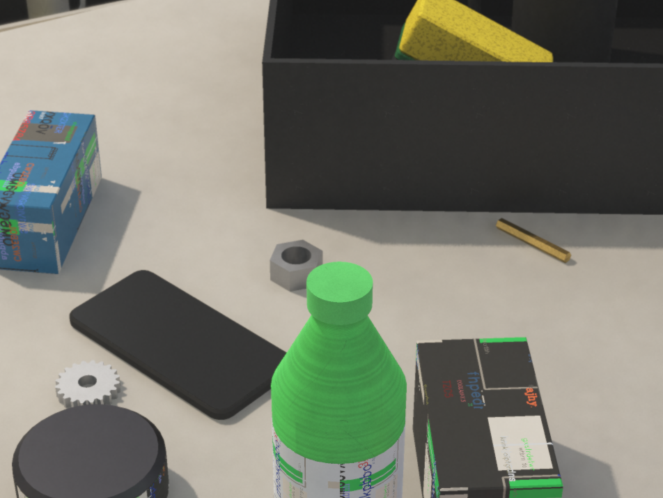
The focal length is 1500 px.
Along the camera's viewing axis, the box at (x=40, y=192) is 99.9 centimetres out.
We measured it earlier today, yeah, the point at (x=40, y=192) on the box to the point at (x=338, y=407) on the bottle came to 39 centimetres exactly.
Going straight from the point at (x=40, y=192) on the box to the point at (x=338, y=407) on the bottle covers 39 centimetres.
